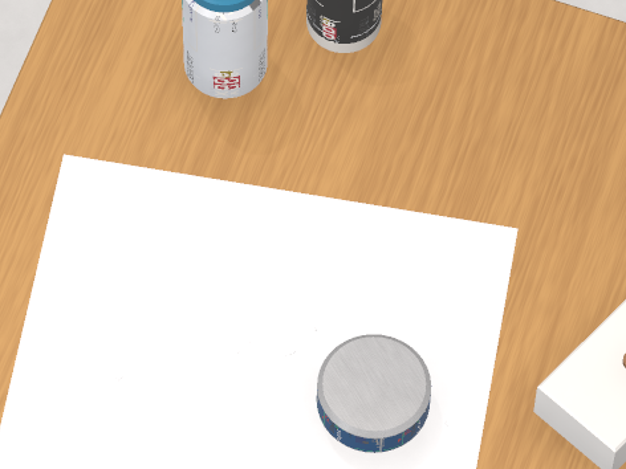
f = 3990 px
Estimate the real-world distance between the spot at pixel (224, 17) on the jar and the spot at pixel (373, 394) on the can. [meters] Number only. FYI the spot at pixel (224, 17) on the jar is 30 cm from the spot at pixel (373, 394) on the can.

0.3

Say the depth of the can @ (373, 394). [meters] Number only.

2.92

